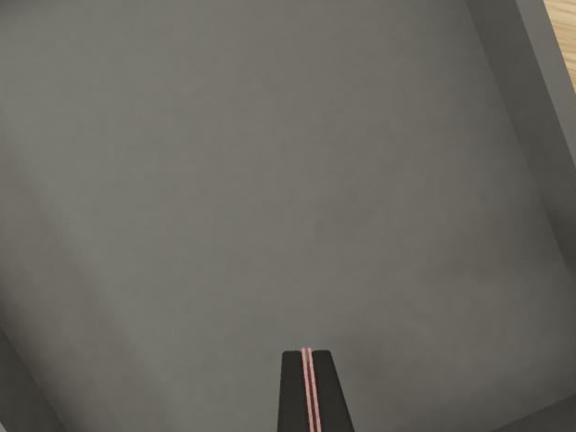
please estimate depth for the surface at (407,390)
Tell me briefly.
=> 16 cm.
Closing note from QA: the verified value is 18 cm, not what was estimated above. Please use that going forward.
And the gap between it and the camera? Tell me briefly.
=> 18 cm.
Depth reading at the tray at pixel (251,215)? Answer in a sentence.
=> It's 16.3 cm away.
